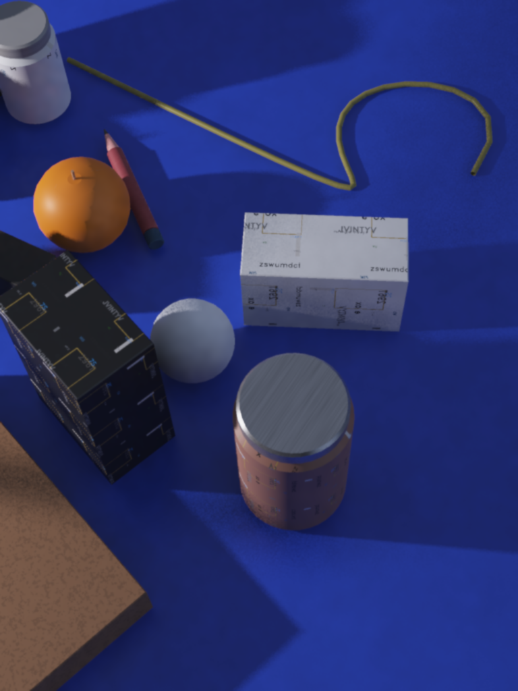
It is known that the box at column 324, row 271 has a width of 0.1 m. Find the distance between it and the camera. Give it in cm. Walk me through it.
True span = 10.0 cm (from the question)
Endpoints: (241, 269), (407, 275)
Apparent span = sqrt((407 - 241)**2 + (275 - 269)**2) = 166 px
Focal length ~ 1090 px
Distance from the camera = focal length * true span / apparent span = 1090 * 10.0 / 166 = 65.7 cm
